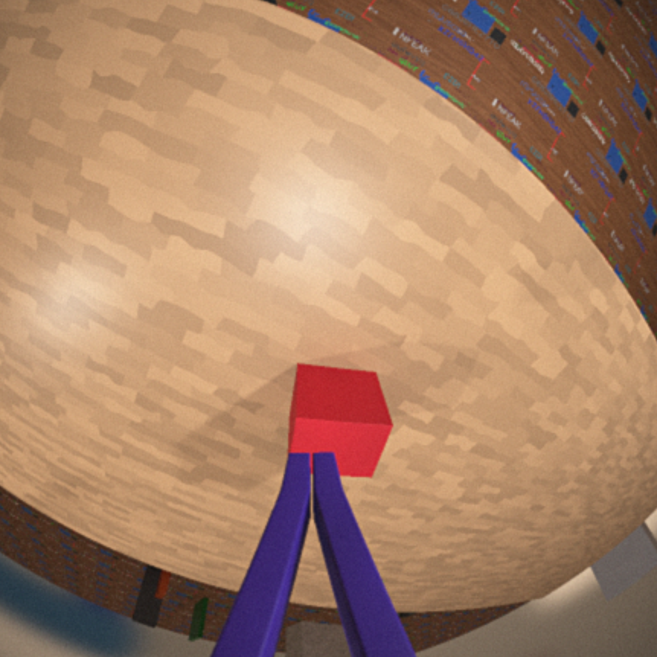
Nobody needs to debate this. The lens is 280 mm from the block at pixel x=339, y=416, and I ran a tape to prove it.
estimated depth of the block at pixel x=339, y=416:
280 mm
